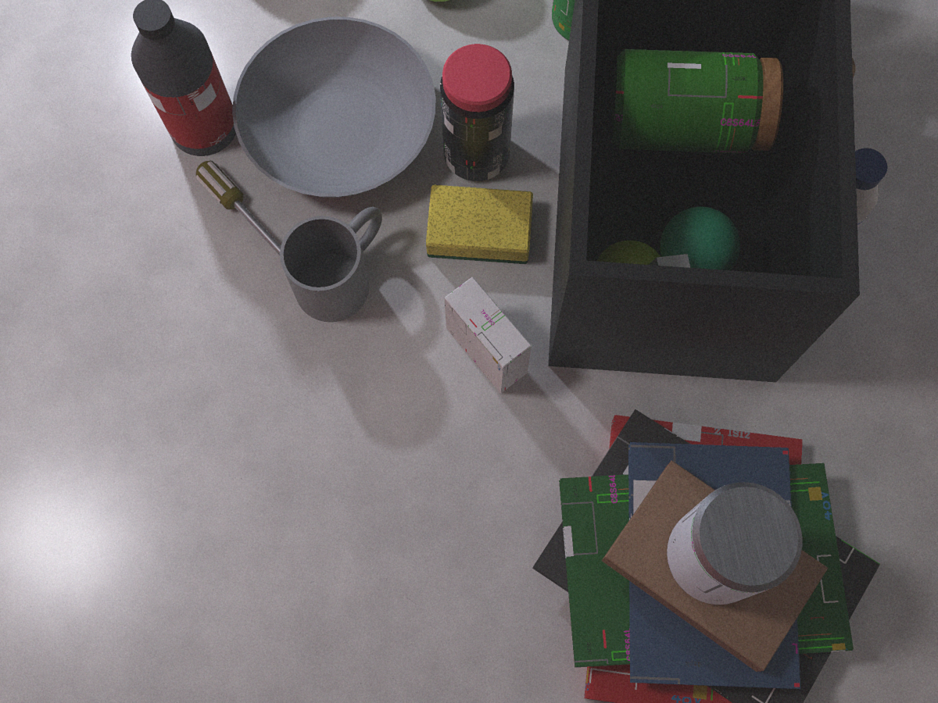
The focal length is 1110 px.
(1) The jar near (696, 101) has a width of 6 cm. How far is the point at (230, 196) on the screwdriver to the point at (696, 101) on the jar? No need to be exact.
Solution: 34 cm.
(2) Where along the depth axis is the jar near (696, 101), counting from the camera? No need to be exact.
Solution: 67 cm.
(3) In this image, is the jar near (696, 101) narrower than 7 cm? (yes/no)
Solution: Yes.
